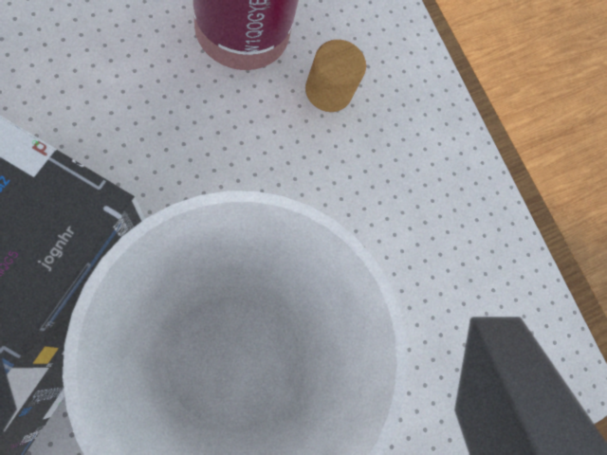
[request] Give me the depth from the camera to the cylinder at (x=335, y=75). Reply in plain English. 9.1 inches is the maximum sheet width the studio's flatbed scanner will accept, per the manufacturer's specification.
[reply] The distance between the lens and the cylinder at (x=335, y=75) is 10 inches.
